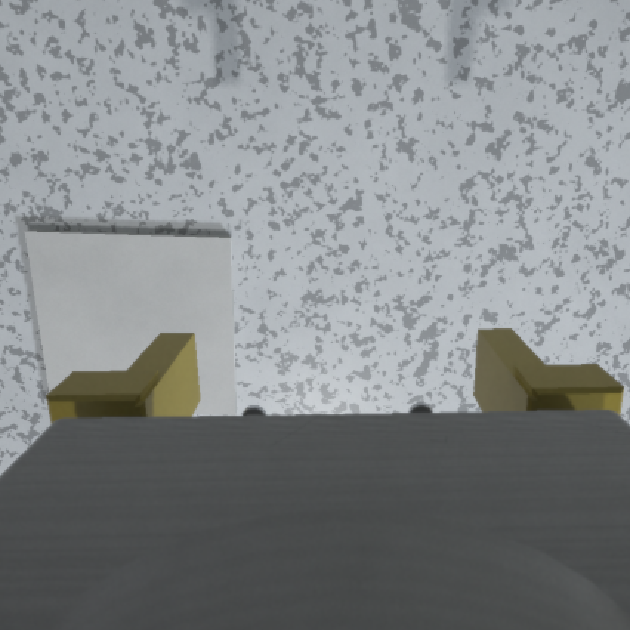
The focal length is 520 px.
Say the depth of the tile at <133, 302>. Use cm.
26.3
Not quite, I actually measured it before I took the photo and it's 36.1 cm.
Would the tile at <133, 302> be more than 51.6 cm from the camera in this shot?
no
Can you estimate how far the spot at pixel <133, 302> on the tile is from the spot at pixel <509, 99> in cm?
27.8
